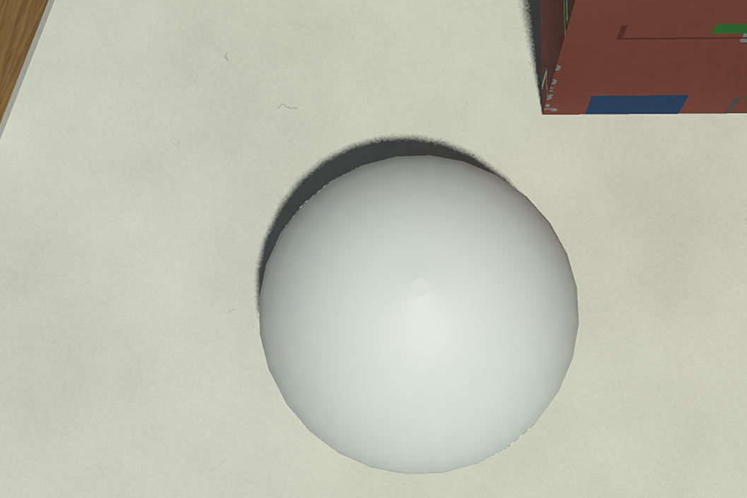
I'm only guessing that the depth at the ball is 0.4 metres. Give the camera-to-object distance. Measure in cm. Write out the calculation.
True size ≈ 6.4 cm
Endpoints: (290, 221), (546, 407)
Apparent size = √((546 - 290)² + (407 - 221)²) = 316 px
Focal length ≈ 1800 px
Distance = focal length × true size / apparent size = 1800 × 6.4 / 316 = 36.5 cm
